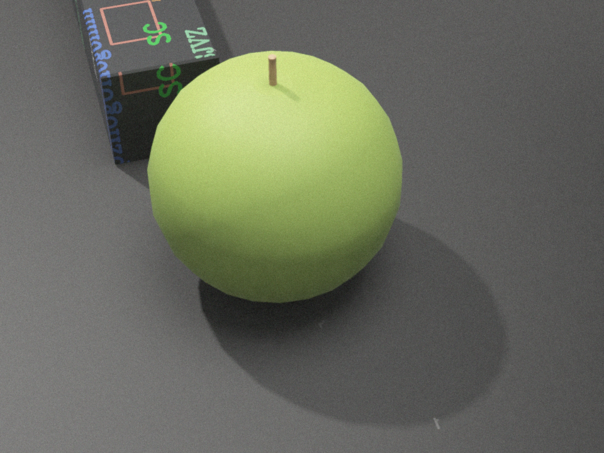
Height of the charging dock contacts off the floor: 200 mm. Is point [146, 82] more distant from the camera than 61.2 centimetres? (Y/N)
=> N
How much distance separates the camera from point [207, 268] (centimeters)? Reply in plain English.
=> The camera sees point [207, 268] at a depth of 34.8 centimetres.
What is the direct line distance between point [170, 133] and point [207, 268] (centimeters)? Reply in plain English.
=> A straight line from point [170, 133] to point [207, 268] would be 4.4 centimetres long.
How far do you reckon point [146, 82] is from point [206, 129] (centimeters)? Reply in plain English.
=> The segment joining point [146, 82] and point [206, 129] has a length of 8.1 centimetres.
